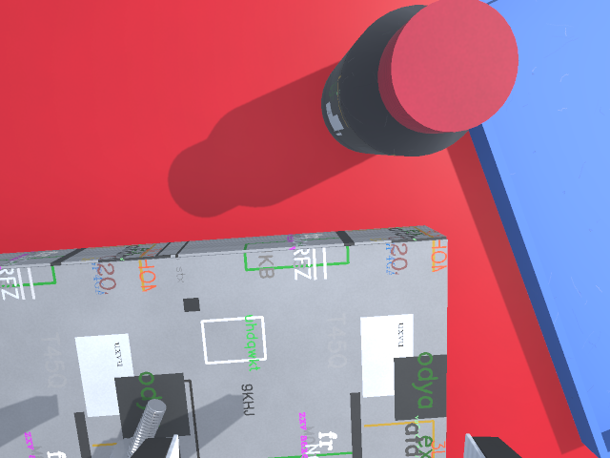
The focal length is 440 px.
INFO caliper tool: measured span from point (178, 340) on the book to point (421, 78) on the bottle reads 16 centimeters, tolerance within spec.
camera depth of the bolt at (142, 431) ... 20.1 centimeters
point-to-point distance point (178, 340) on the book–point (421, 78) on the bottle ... 16 centimeters
